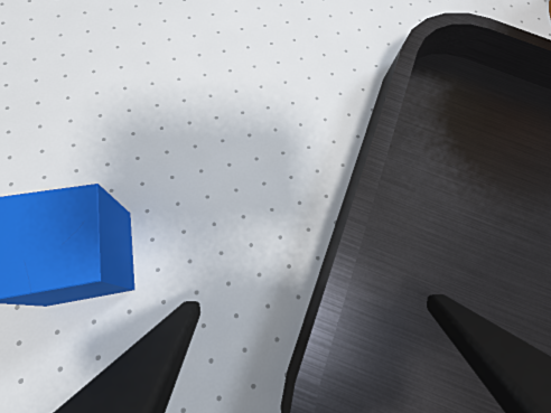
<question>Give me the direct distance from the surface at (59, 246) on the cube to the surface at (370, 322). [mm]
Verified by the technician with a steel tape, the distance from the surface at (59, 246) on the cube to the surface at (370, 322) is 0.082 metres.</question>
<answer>I get 82 mm.</answer>
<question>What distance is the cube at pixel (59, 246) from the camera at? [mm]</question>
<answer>The depth is 72 mm.</answer>
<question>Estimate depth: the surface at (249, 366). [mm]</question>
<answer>88 mm from the camera.</answer>
